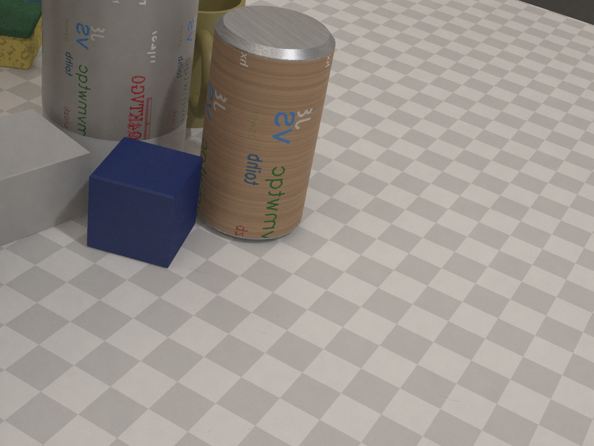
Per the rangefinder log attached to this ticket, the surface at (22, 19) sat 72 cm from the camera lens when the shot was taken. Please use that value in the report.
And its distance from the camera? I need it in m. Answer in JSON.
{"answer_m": 0.72}

